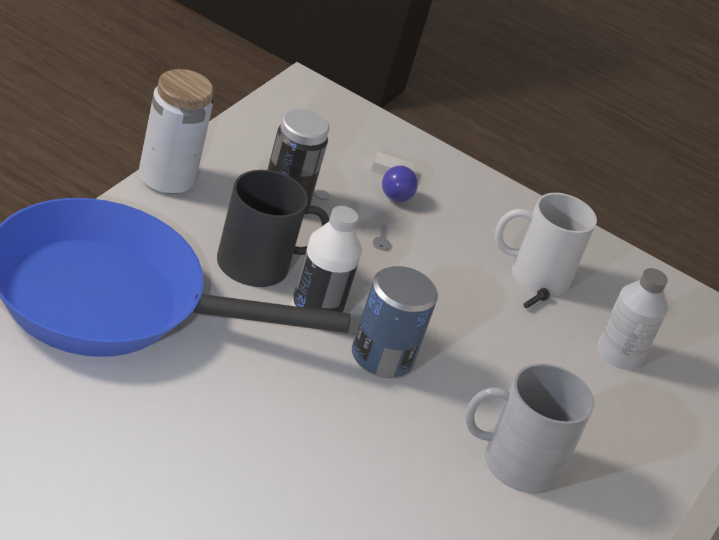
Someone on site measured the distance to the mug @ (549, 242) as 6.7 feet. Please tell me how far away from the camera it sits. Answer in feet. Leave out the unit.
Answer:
6.7
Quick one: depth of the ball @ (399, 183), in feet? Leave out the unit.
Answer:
7
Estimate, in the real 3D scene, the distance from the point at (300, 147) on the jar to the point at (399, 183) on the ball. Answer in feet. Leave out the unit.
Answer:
0.6
